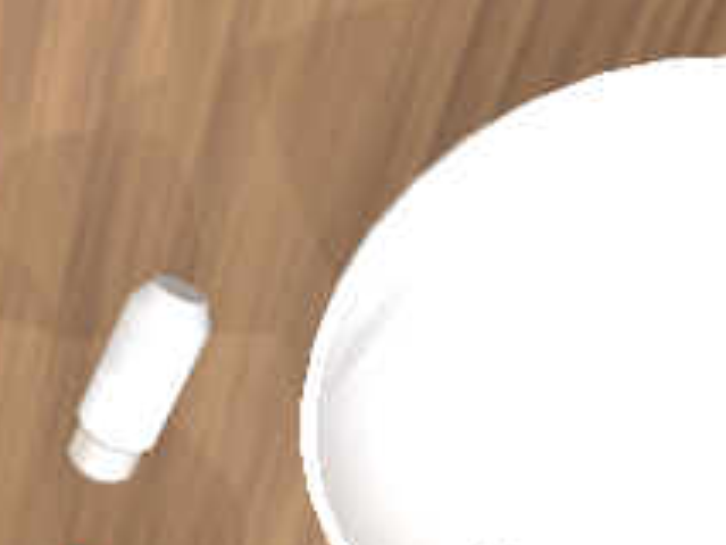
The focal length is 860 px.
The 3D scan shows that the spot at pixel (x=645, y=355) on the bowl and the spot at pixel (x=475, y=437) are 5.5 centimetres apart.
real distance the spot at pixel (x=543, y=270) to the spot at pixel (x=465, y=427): 5.3 centimetres
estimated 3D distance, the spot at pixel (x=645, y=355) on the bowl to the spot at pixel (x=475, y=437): 5.5 centimetres
